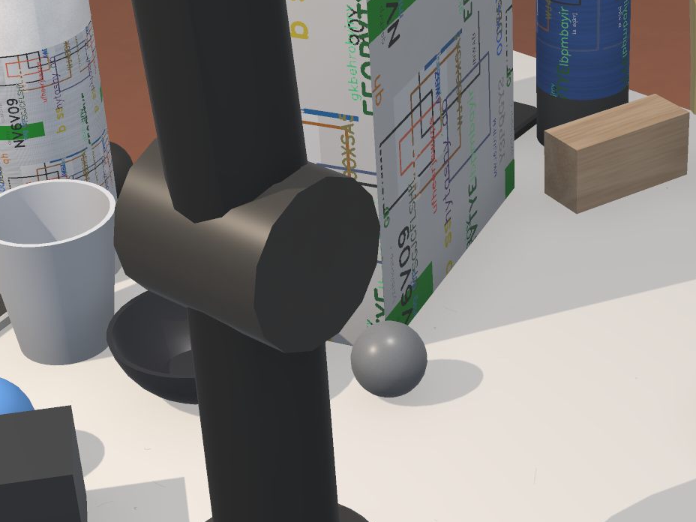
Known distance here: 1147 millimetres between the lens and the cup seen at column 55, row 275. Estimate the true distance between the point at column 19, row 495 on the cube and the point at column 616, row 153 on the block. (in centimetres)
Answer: Approx. 55.8 cm.
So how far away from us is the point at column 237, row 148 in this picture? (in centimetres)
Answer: Approx. 78 cm.
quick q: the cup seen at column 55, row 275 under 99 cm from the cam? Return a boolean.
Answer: False
